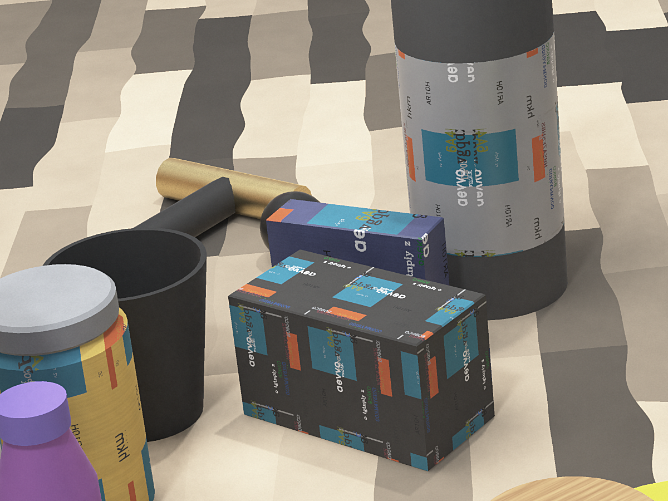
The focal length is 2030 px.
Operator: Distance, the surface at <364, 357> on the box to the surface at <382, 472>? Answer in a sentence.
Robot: My estimate is 59 millimetres.
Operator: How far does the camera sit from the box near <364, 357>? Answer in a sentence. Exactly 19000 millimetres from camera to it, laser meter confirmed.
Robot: I think there's been a mix-up: it looks like 1004 millimetres, not 19000 millimetres.
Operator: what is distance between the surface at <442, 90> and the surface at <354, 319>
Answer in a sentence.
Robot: My estimate is 155 millimetres.
